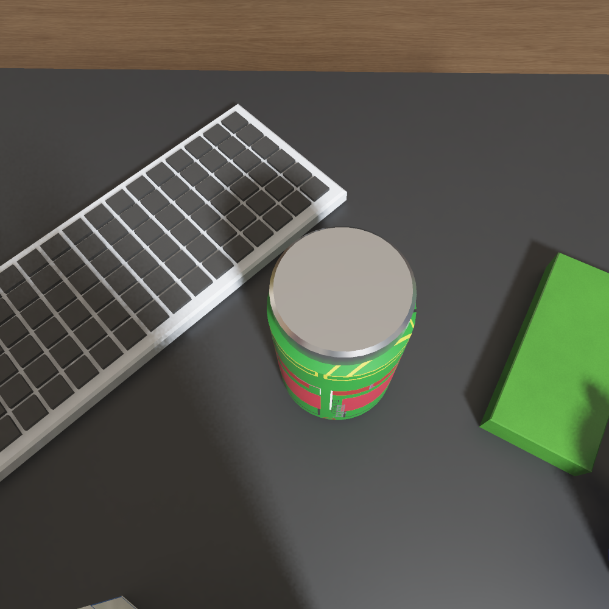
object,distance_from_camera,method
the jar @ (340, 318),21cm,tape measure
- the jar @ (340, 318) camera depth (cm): 21
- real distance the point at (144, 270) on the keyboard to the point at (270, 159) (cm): 12.4
